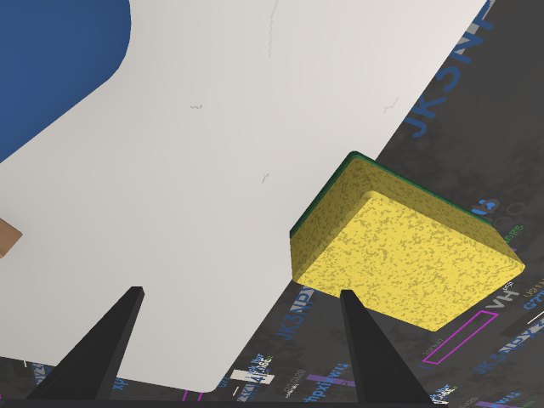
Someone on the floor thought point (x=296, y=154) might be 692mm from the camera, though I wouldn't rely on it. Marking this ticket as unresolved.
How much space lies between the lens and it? 156mm
